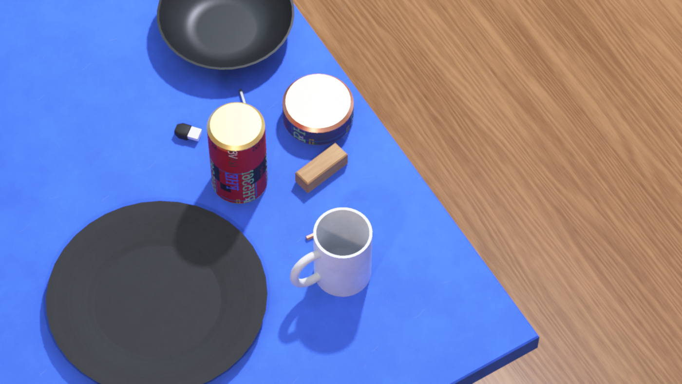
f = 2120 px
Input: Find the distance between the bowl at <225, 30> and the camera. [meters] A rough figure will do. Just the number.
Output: 2.6
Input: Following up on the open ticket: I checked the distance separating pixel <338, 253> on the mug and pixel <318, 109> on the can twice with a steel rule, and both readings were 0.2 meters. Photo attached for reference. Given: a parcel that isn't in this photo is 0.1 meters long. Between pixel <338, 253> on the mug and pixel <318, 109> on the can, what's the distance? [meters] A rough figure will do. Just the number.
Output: 0.2
